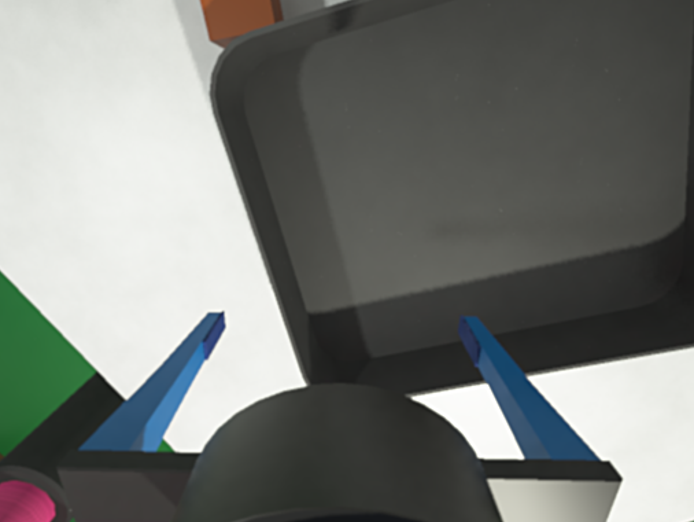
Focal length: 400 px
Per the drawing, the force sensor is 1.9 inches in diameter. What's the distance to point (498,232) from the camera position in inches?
11.5

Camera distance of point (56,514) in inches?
14.7

